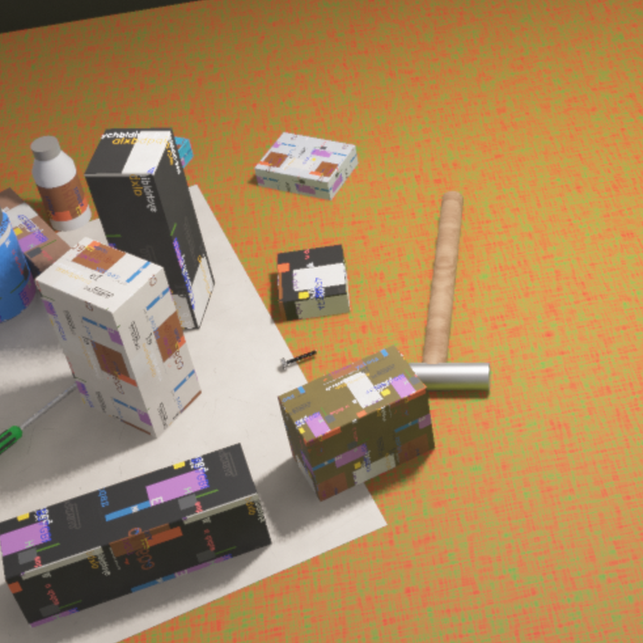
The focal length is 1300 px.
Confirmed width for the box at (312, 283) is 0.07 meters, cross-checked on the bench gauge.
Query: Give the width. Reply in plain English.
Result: The physical width of the box at (312, 283) comes out to 0.07 meters.
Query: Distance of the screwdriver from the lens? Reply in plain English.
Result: The camera depth at the screwdriver is 1.22 meters.
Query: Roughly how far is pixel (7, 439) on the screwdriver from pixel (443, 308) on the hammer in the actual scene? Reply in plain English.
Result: Measured point to point, pixel (7, 439) on the screwdriver and pixel (443, 308) on the hammer are 0.43 meters apart.
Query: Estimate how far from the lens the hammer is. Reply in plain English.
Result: In camera coordinates, the hammer has a depth of 1.28 meters.
